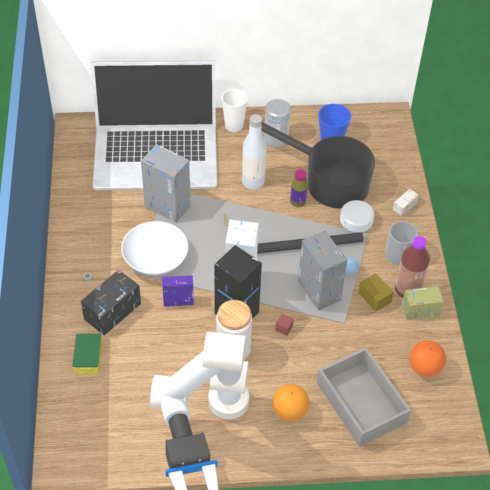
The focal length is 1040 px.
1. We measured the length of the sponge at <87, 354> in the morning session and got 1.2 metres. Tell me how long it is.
That 1.2 metres doesn't fit this picture. I'd estimate 0.09 metres.
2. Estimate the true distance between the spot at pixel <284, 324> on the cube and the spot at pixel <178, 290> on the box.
0.26 metres
